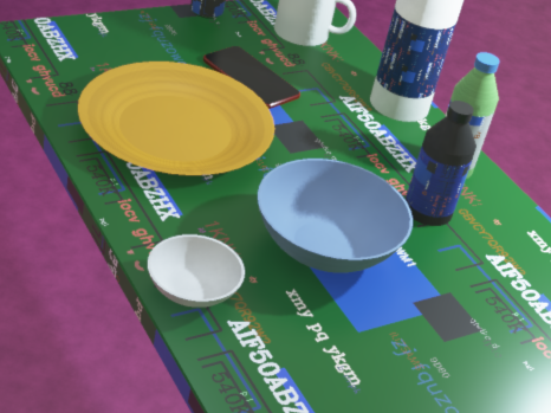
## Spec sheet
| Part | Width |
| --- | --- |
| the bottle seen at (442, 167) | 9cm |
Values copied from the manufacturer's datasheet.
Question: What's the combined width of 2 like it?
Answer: That comes to 18cm.

